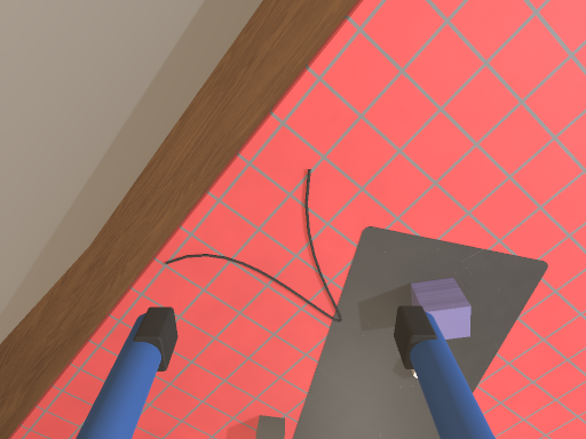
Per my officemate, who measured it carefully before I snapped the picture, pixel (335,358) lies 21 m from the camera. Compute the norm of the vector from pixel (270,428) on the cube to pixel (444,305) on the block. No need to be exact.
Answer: 13 inches
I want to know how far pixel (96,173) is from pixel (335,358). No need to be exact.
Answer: 19 inches
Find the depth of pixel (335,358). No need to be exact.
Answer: 21 m can't be right. It looks like about 21 inches.
